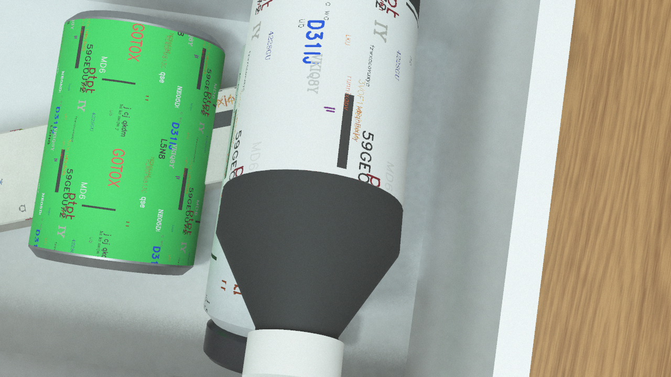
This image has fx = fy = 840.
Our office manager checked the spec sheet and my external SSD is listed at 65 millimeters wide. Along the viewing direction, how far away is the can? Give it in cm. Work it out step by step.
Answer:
True size ≈ 7.1 cm
Edges: (46, 130), (209, 155)
Apparent size = √((209 - 46)² + (155 - 130)²) = 165 px
Distance = focal length × true size / apparent size = 840 × 7.1 / 165 = 36.1 cm
